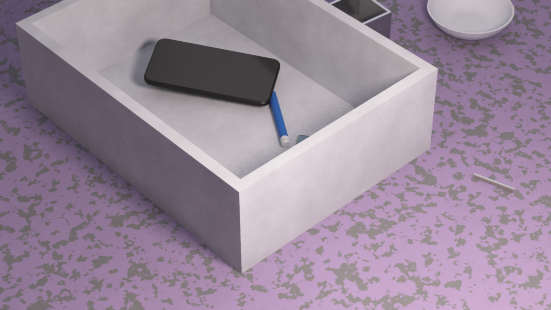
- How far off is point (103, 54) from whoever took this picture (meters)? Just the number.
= 1.66
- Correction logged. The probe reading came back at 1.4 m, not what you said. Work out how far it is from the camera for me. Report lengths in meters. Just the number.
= 1.4
